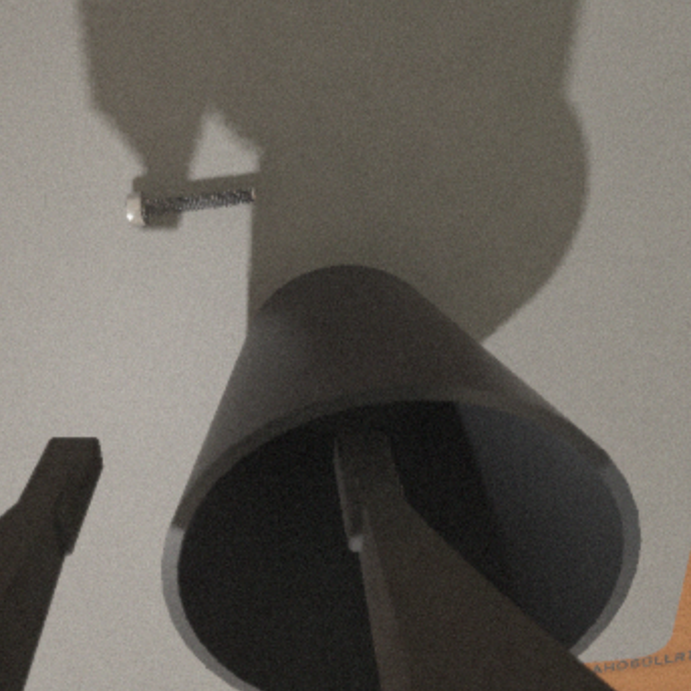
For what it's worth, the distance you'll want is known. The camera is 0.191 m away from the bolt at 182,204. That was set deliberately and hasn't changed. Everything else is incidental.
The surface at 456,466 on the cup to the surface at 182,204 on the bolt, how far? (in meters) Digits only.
0.138
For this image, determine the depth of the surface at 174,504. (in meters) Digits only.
0.274
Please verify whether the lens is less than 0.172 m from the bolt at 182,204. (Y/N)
N.
